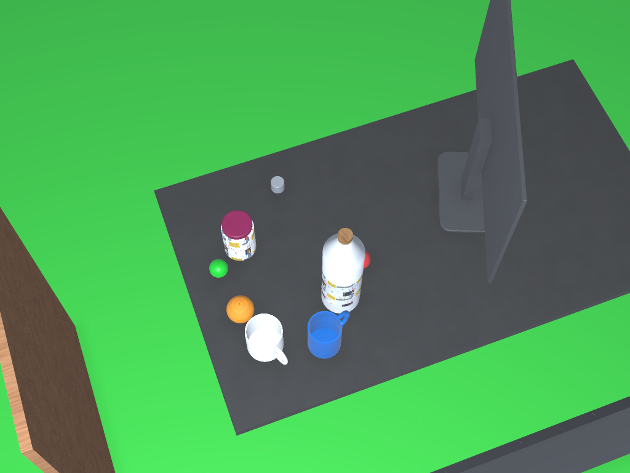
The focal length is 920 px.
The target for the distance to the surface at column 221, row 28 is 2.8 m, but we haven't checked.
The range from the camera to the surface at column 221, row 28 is 3.25 m.
